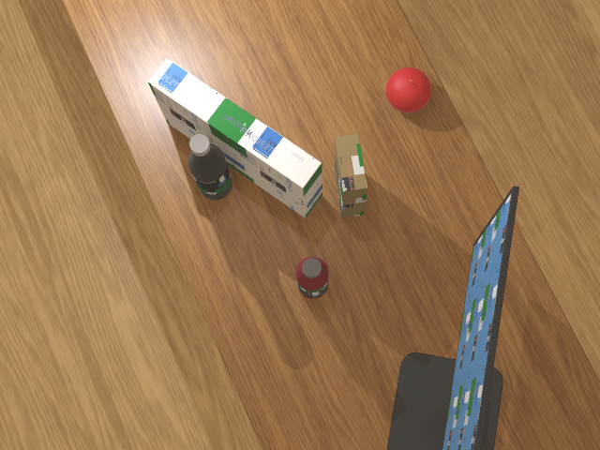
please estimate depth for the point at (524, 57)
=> 2.54m
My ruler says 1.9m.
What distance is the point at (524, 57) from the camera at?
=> 1.9m
